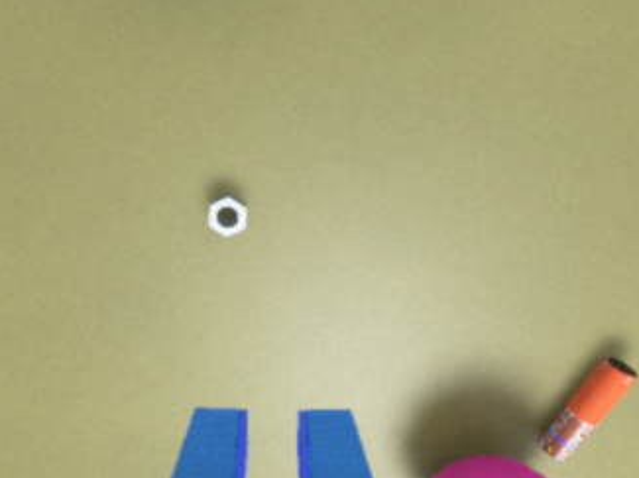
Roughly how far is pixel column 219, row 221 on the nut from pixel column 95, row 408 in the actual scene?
111 millimetres
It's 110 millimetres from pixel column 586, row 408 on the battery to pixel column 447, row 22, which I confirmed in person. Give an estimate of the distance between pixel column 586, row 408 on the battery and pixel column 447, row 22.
110 millimetres
